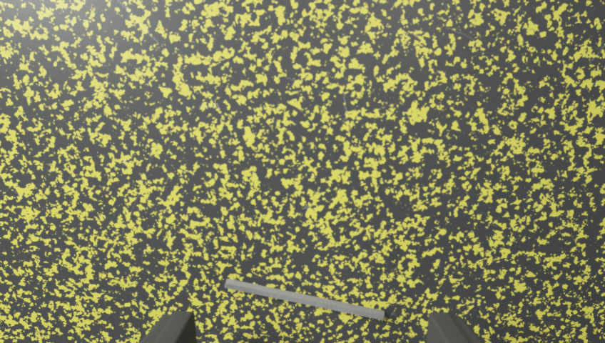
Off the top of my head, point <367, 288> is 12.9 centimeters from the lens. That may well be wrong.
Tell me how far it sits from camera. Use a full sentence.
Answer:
In camera coordinates, point <367, 288> has a depth of 13.8 centimeters.
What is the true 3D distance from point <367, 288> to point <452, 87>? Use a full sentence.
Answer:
Measured point to point, point <367, 288> and point <452, 87> are 8.7 centimeters apart.
